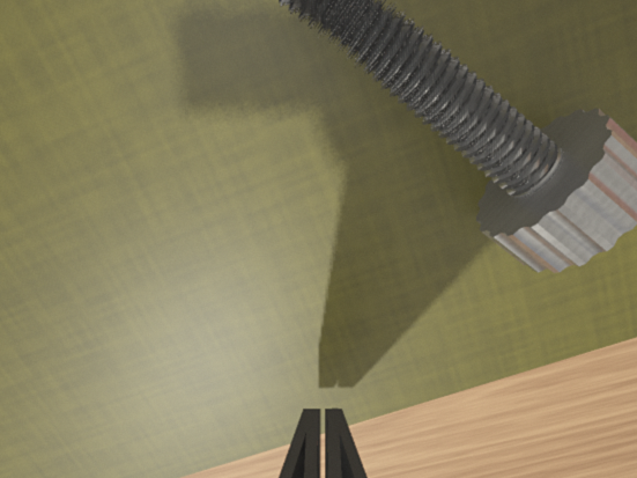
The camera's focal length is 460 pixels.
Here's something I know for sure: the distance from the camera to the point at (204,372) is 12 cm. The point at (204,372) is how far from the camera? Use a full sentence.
Seen from the camera, the point at (204,372) lies at a depth of 12 cm.
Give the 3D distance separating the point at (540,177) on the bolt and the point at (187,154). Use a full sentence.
A string stretched from the point at (540,177) on the bolt to the point at (187,154) would measure 7.1 cm.
